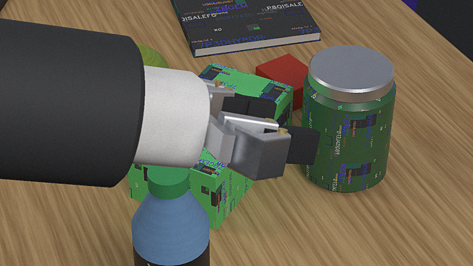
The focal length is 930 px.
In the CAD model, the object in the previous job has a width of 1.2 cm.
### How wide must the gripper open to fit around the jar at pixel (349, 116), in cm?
8.2 cm

